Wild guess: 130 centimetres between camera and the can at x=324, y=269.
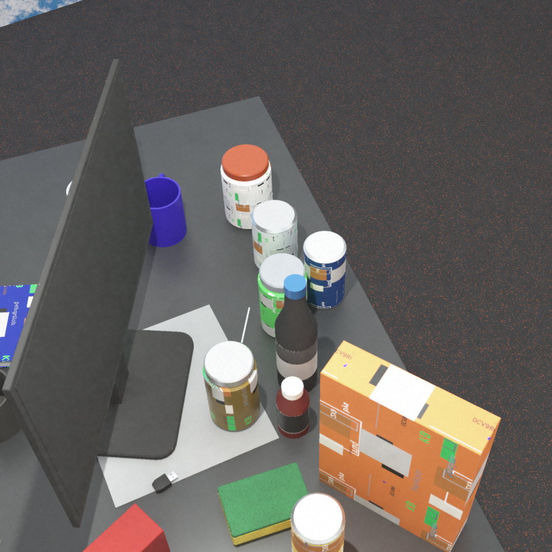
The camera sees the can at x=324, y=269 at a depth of 130.4 centimetres.
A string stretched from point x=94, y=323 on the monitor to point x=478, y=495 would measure 141.5 centimetres.
